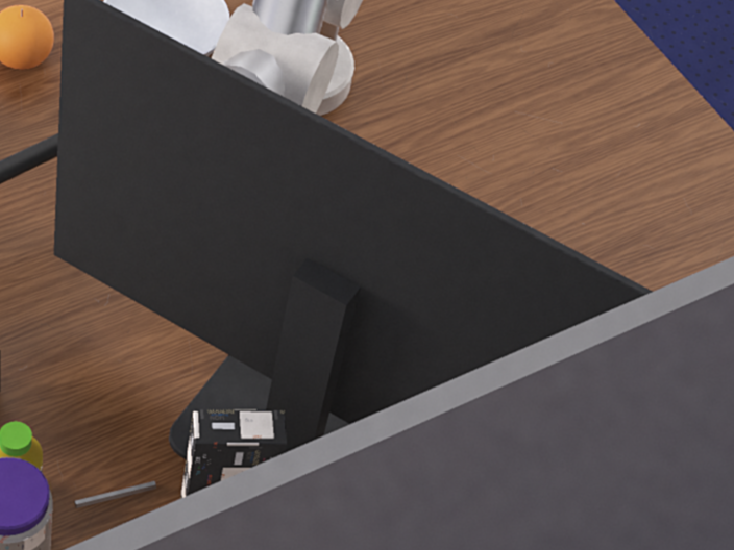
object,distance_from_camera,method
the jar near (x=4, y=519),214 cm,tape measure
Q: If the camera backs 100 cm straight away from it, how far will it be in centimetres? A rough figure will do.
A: 314 cm
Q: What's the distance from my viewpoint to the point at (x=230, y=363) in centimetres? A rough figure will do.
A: 251 cm
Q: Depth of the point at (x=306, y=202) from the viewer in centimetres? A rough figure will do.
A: 213 cm
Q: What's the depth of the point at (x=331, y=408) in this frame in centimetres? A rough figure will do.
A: 237 cm
